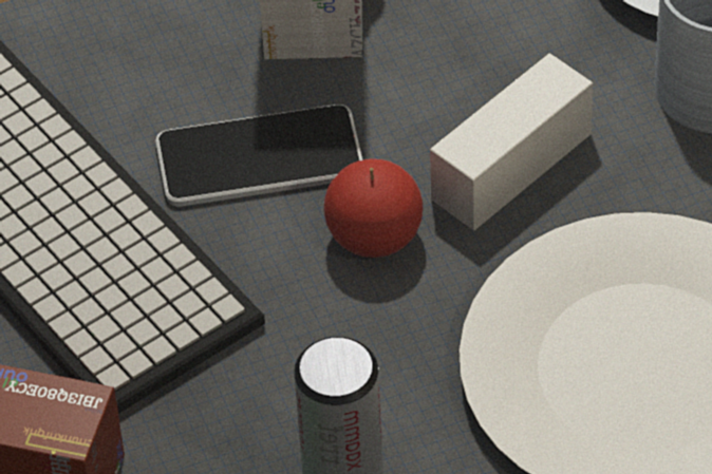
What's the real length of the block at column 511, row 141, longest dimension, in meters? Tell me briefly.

Around 0.14 m long.

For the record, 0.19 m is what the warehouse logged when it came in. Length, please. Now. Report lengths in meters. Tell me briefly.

No need to estimate: it's 0.19 m.

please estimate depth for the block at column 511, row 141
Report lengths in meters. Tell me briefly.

That's 3.2 m.

